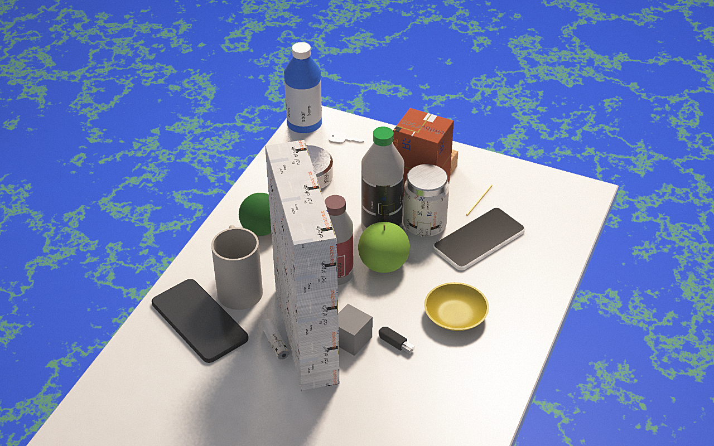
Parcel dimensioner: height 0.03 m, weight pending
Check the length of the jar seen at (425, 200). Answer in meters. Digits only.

0.11

